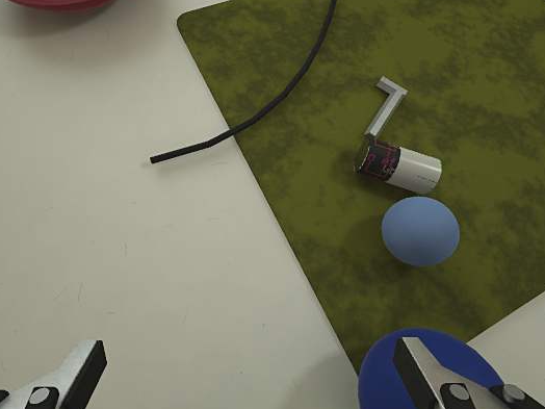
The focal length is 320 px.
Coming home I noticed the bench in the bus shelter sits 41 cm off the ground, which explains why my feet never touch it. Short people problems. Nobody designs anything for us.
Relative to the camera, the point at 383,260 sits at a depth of 21.7 cm.
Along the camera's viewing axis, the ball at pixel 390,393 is 14.6 cm out.
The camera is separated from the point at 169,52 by 24.6 cm.
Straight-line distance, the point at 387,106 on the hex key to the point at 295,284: 15.1 cm.
